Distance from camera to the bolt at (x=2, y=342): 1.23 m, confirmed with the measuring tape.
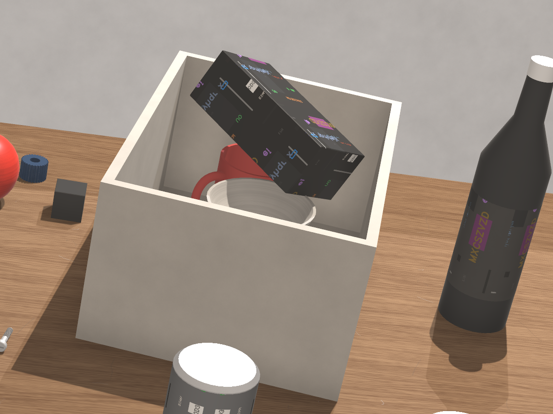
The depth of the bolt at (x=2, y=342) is 1.23 m.
